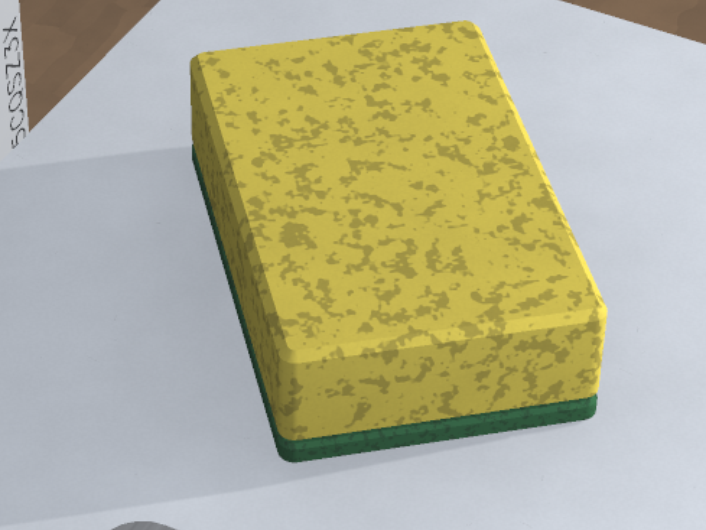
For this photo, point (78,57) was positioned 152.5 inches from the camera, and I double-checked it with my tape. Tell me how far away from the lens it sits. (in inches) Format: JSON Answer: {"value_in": 152.5}
